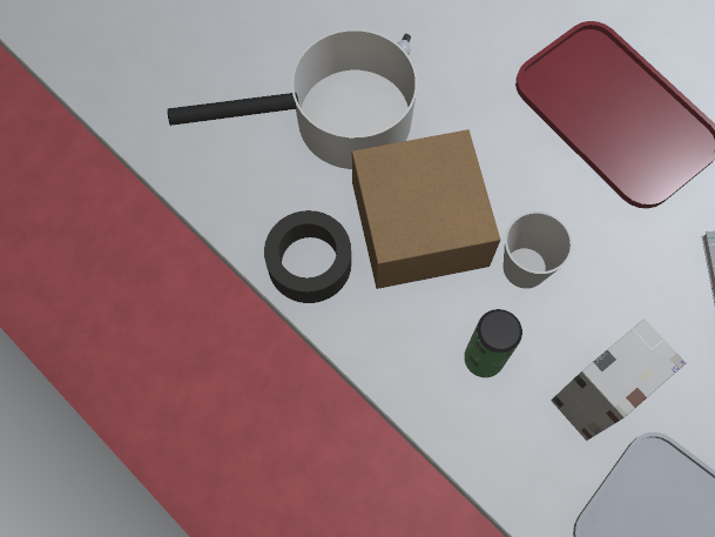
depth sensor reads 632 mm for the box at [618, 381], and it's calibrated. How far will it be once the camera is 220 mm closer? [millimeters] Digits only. 412
